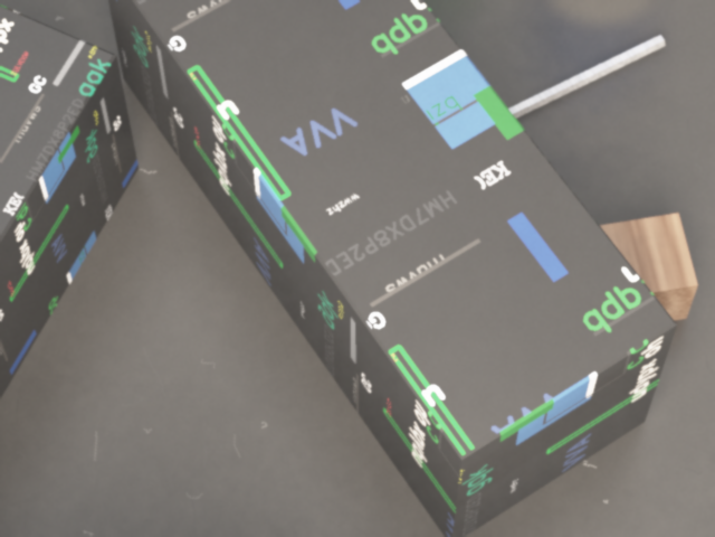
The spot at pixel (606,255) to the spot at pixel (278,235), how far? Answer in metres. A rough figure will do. Roughly 0.09 metres.
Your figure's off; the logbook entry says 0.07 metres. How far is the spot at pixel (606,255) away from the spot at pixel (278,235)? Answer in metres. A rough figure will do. 0.07 metres.
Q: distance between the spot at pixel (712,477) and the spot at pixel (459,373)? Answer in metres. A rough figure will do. Roughly 0.08 metres.
